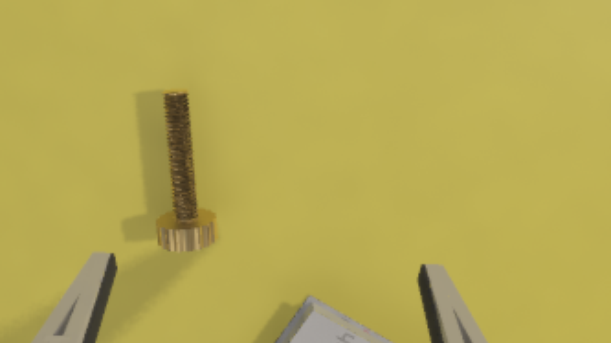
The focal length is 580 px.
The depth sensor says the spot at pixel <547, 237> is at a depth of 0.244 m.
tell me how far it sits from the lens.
0.244 m

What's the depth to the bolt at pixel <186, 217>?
0.208 m

